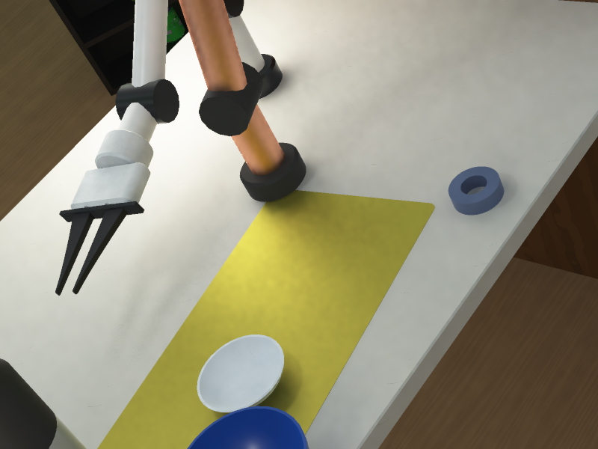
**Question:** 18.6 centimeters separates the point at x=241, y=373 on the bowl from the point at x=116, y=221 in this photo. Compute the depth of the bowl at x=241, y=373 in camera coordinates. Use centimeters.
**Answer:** 94.3 centimeters

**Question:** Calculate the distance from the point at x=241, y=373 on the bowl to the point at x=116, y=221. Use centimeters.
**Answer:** 18.6 centimeters

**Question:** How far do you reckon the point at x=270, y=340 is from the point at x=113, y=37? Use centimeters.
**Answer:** 168 centimeters

